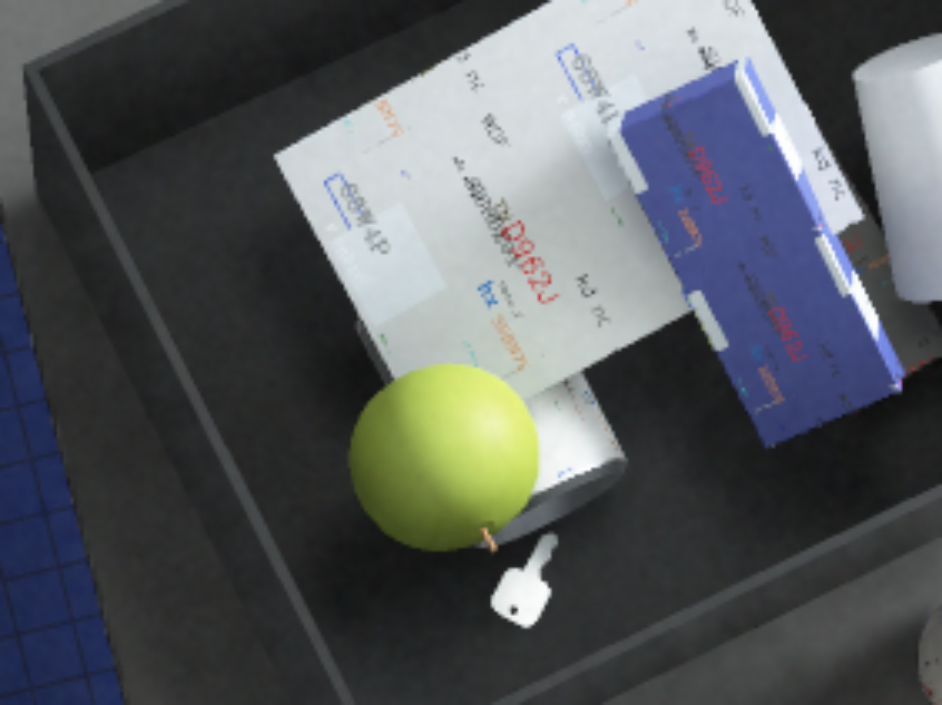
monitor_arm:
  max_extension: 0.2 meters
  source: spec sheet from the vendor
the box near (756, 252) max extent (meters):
0.15
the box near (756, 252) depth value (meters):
1.49
